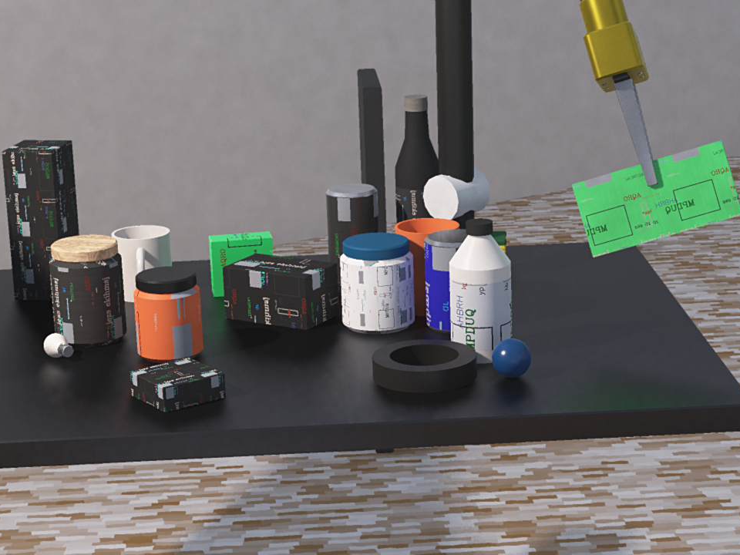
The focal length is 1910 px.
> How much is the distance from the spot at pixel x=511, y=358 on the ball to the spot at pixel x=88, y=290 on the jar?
51 cm
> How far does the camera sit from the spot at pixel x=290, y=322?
228 cm
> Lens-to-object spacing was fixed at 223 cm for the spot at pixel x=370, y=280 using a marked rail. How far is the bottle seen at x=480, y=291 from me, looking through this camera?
211 cm
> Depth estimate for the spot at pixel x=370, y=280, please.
223 cm
